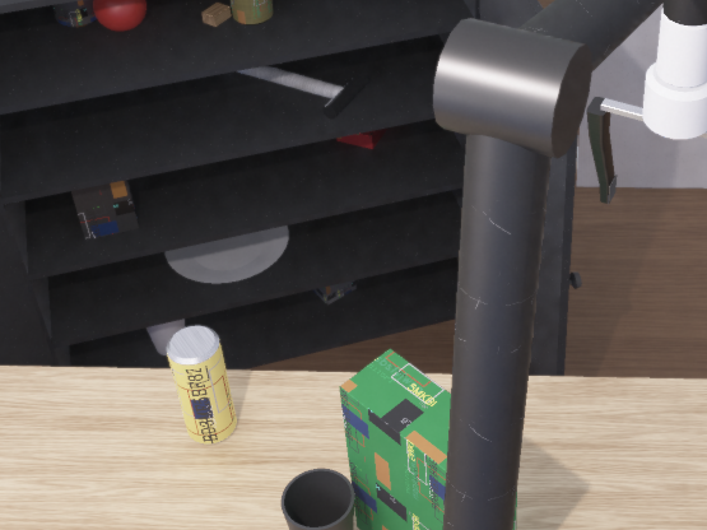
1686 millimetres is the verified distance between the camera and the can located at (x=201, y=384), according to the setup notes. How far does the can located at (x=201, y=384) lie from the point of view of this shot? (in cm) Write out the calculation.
Depth ≈ 168.6 cm (as stated)
Answer: 168.6 cm
